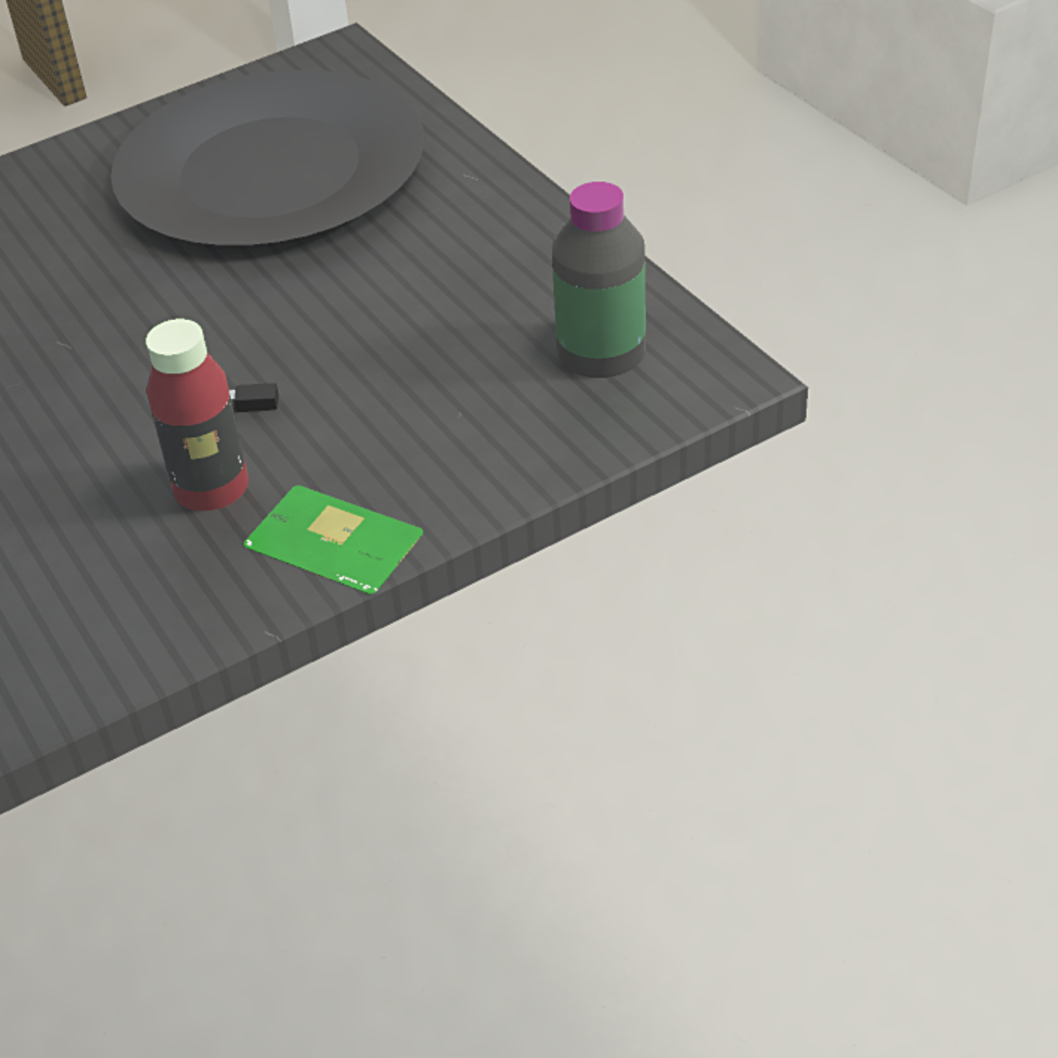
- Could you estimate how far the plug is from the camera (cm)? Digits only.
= 104
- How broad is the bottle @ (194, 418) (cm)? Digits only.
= 4.2
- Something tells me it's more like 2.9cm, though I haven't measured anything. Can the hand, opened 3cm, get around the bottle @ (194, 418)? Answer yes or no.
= No
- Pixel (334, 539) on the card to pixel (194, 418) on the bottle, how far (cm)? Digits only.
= 10.1
